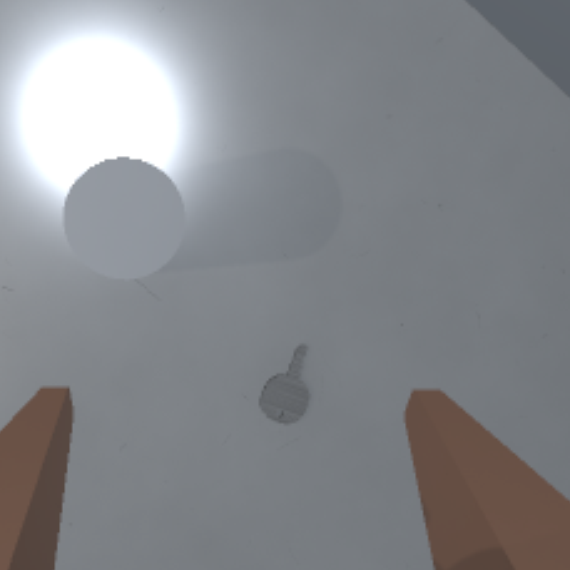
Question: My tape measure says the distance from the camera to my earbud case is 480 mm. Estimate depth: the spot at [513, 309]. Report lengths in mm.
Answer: 391 mm.

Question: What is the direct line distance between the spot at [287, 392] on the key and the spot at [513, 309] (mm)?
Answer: 142 mm.

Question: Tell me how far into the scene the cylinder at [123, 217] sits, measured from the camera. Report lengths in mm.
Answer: 251 mm.

